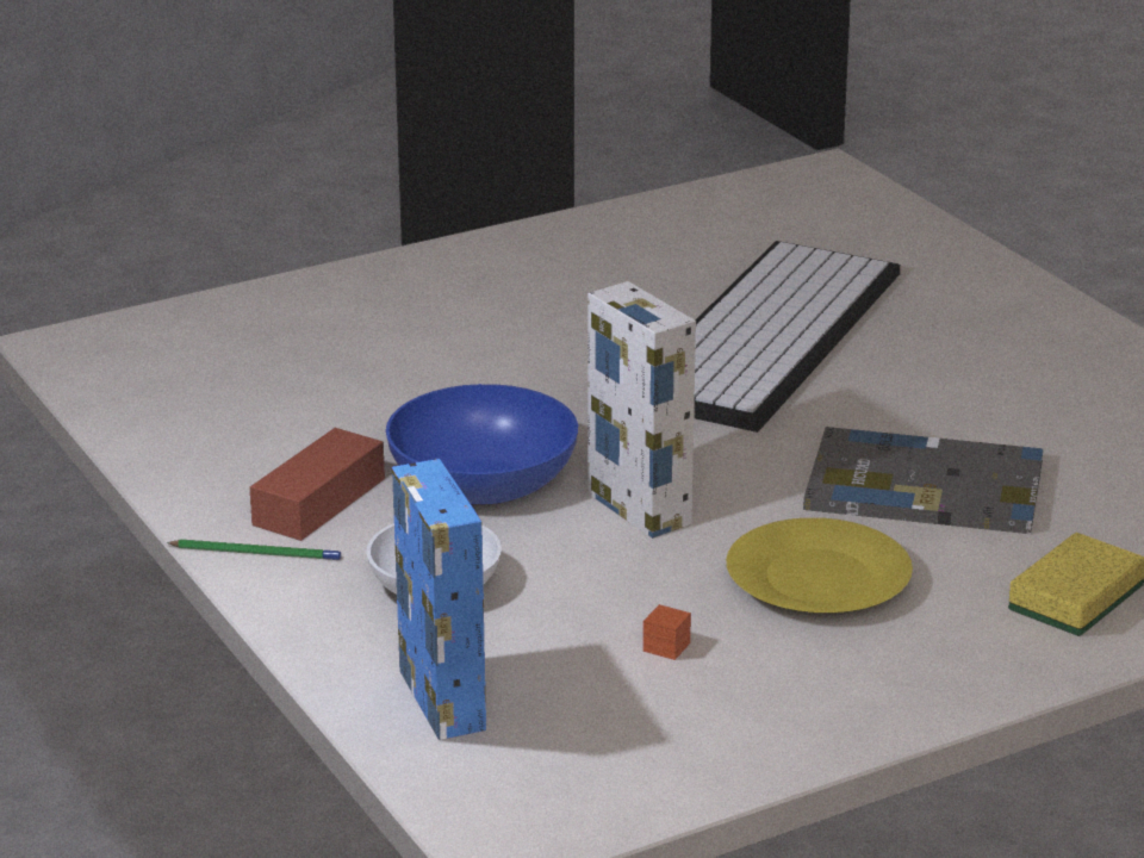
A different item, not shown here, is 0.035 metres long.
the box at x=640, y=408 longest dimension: 0.2 metres
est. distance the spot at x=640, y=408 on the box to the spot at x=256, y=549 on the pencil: 0.33 metres
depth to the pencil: 2.22 metres
